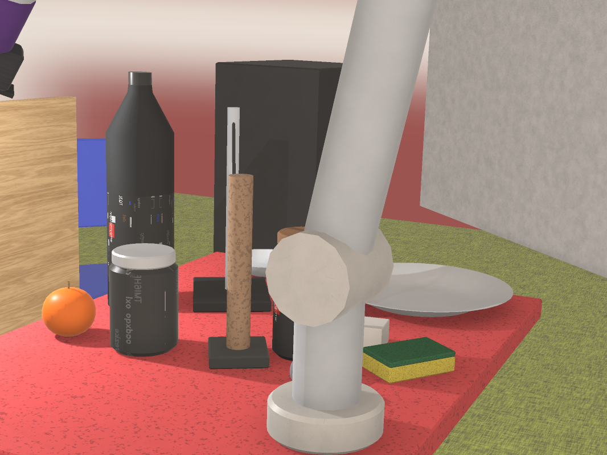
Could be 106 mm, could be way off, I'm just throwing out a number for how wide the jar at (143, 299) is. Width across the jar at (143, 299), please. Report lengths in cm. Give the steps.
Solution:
Distance from the camera ≈ 109.2 cm
Endpoints: (109, 300), (177, 300)
Size in the image = 177 - 109 = 68 px
Focal length ≈ 950 px
Physical size = distance from the camera · size in the image / focal length = 109.2 · 68 / 950 = 7.8 cm
